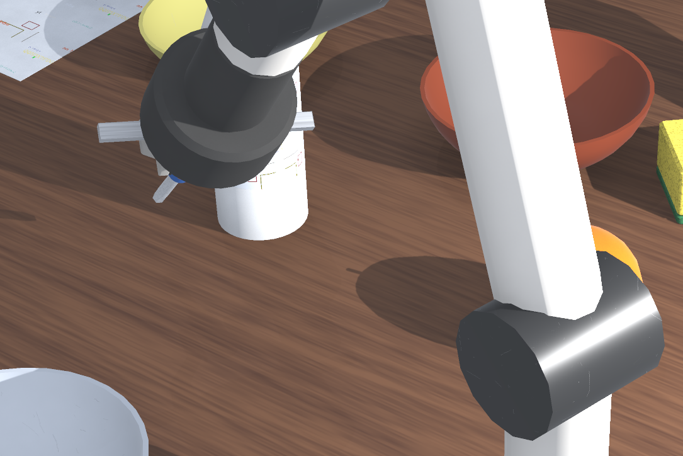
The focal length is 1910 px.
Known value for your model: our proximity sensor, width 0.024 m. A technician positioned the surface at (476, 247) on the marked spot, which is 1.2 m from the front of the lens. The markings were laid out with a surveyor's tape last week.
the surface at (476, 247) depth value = 1.2 m
